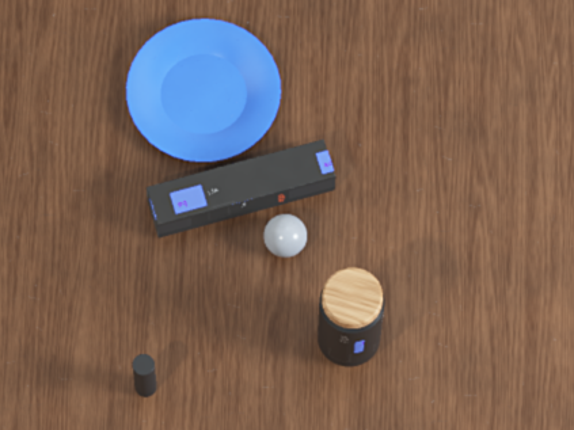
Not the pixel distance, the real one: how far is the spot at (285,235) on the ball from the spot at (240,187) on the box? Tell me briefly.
About 0.07 m apart.
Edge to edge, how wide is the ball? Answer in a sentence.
It measures about 0.04 m.
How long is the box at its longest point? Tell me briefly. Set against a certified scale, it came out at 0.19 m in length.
0.19 m.
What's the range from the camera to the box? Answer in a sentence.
It's 3.23 m away.
